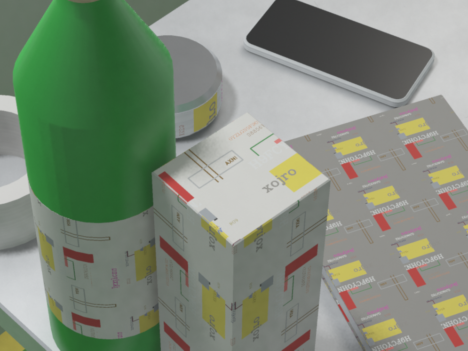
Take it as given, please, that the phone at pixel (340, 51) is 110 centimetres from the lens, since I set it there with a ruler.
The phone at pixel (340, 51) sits 110 centimetres from the camera.
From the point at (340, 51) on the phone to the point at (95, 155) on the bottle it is 40 centimetres.
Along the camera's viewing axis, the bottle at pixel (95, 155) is 74 centimetres out.
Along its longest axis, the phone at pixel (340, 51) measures 15 centimetres.
